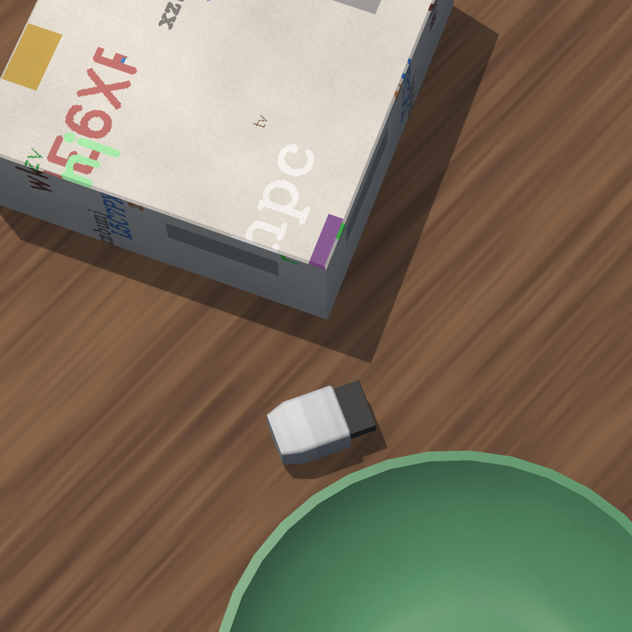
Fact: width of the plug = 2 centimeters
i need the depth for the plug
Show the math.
Real span = 2.0 cm (from the question)
Edge pixels: (310, 392), (332, 453)
Span in pixels = sqrt((332 - 310)^2 + (453 - 392)^2) = 65 px
Focal length: about 2100 px
Depth = focal length * real span / span in pixels = 2100 * 2.0 / 65 = 64.6 cm
